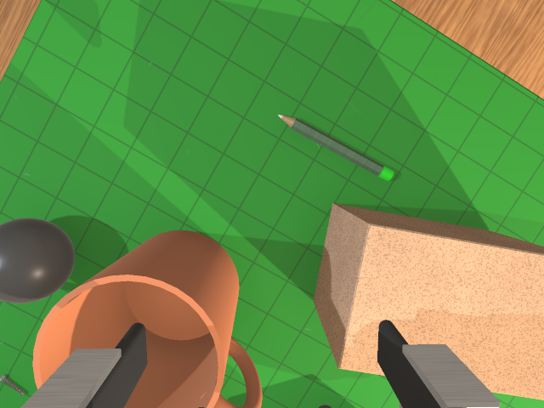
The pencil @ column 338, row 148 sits 26.2 cm from the camera.
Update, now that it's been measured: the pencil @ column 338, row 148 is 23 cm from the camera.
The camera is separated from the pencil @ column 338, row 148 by 23 cm.
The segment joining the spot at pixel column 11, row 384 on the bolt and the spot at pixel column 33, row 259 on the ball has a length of 11.6 cm.
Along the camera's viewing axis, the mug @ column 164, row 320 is 24.3 cm out.
